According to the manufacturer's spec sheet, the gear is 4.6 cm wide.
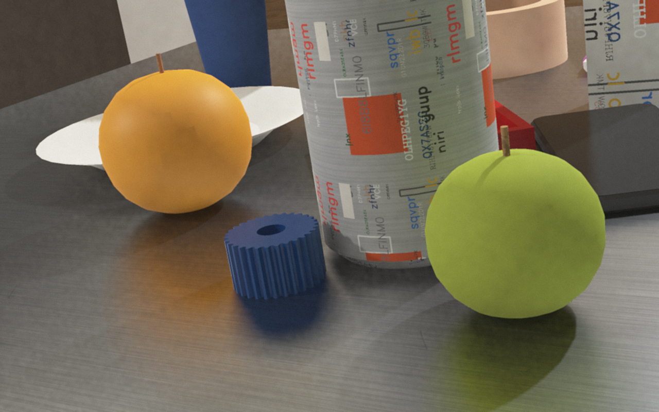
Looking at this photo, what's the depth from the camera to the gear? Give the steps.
Actual size ≈ 4.6 cm, as given
Edges: (229, 264), (322, 247)
Size in the image = √((322 - 229)² + (264 - 247)²) = 95 px
Focal length ≈ 910 px
Depth = focal length × actual size / size in the image = 910 × 4.6 / 95 = 44.1 cm
